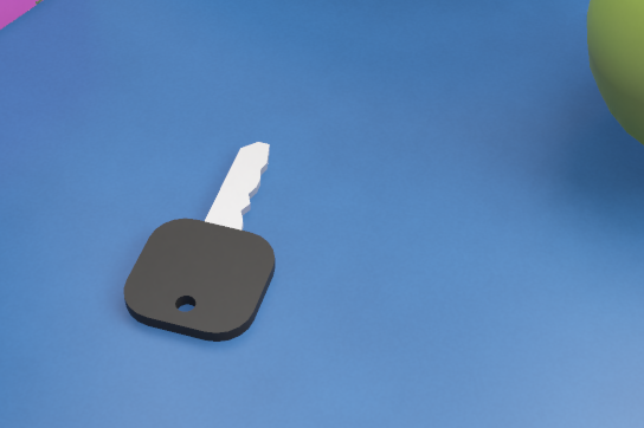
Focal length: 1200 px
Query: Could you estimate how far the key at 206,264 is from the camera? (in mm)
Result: 242mm
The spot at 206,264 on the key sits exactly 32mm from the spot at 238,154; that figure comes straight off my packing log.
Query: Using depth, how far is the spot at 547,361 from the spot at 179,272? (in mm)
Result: 75mm
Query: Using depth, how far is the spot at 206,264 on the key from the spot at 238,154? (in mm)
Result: 32mm
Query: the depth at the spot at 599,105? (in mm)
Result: 278mm
